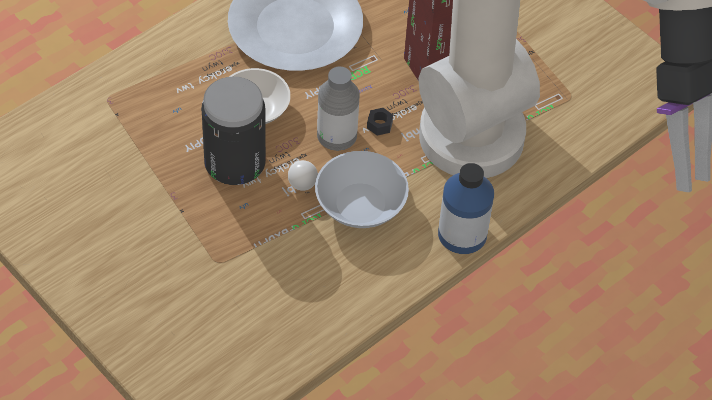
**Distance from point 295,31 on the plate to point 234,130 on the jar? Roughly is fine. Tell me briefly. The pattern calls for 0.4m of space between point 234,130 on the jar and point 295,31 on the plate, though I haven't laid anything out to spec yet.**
About 0.3m, straight-line.

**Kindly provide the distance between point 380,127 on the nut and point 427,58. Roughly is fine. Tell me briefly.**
approx 0.1m

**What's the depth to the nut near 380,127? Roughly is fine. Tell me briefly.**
Roughly 2.3m from the viewpoint.

